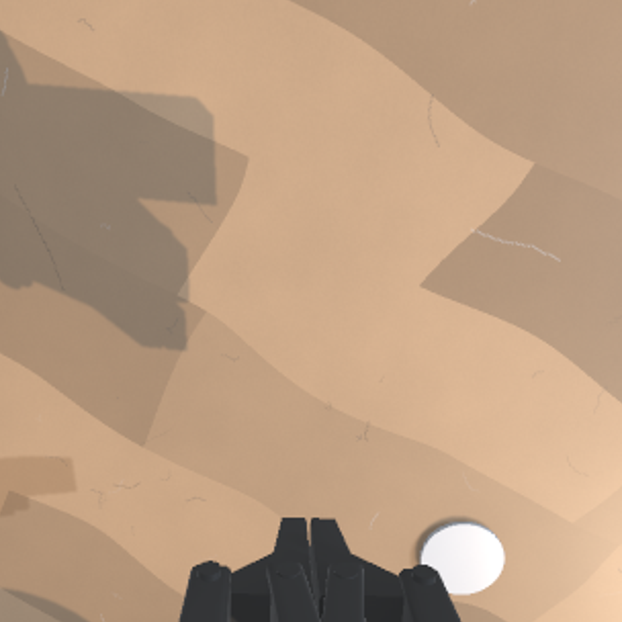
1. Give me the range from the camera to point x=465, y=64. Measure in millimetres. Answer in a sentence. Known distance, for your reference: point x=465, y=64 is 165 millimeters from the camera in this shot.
The camera is separated from point x=465, y=64 by 165 millimeters.
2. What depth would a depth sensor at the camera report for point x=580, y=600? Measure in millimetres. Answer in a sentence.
Point x=580, y=600 sits 189 millimeters from the camera.
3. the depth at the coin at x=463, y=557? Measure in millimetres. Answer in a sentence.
Seen from the camera, the coin at x=463, y=557 lies at a depth of 185 millimeters.
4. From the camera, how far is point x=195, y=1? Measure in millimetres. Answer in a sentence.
Along the camera's viewing axis, point x=195, y=1 is 164 millimeters out.
